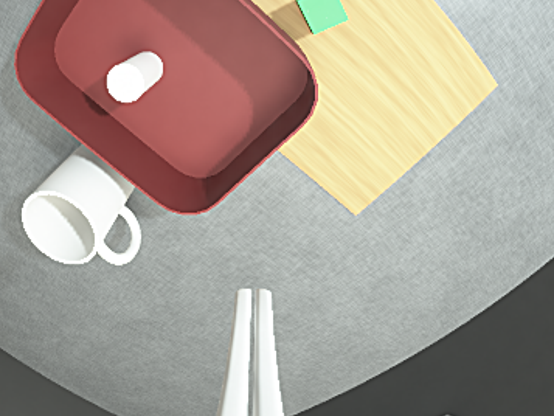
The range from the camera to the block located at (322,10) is 25.8 centimetres.
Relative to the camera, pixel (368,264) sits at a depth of 43.4 centimetres.
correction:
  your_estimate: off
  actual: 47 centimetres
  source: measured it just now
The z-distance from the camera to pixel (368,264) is 47 centimetres.
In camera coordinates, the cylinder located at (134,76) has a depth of 27.8 centimetres.
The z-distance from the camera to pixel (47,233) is 32.6 centimetres.
